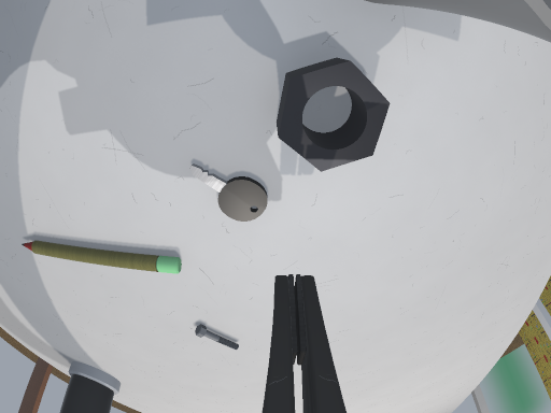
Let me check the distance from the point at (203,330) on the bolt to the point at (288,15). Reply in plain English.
Taking depth into account, the point at (203,330) on the bolt and the point at (288,15) are 0.215 m apart.

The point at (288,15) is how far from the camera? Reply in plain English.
Along the camera's viewing axis, the point at (288,15) is 0.088 m out.

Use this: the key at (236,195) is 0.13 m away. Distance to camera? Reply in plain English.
The distance between the lens and the key at (236,195) is 0.13 m.

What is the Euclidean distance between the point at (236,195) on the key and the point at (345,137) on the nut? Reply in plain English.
The distance from the point at (236,195) on the key to the point at (345,137) on the nut is 0.058 m.

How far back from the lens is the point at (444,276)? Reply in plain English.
In camera coordinates, the point at (444,276) has a depth of 0.182 m.

